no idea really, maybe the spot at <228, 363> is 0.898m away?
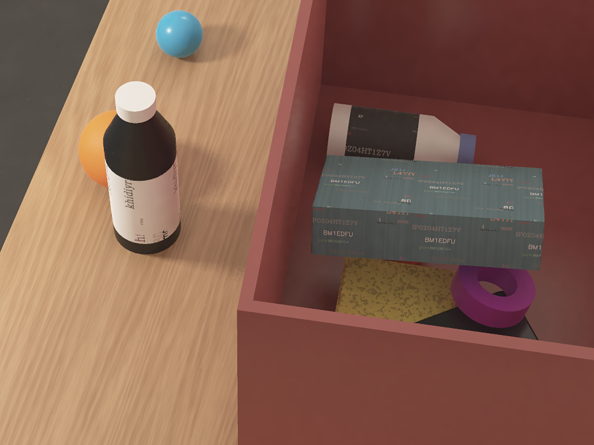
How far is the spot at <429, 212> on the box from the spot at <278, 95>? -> 0.296m
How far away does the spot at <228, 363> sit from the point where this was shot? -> 1.073m
